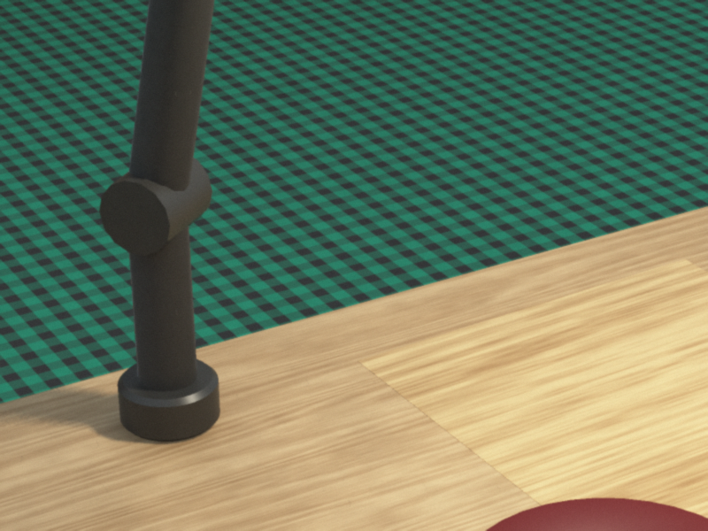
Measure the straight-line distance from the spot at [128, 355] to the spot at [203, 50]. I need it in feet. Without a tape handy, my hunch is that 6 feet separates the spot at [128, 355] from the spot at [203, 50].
5.2 feet
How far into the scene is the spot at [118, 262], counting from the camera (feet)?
10.7 feet
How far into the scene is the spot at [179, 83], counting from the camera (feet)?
4.8 feet
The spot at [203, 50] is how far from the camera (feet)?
4.8 feet
